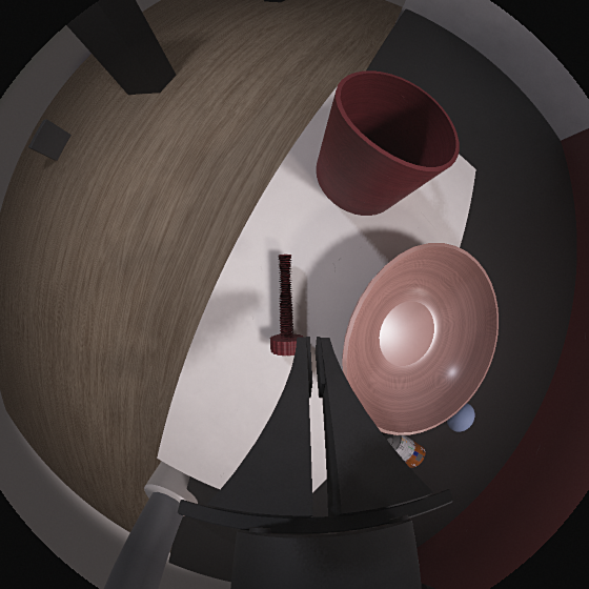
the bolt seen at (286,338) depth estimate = 17.9 cm
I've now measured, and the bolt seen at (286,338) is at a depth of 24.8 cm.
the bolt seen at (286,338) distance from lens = 24.8 cm
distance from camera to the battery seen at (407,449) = 25.3 cm
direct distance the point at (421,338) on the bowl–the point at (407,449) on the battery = 18.3 cm
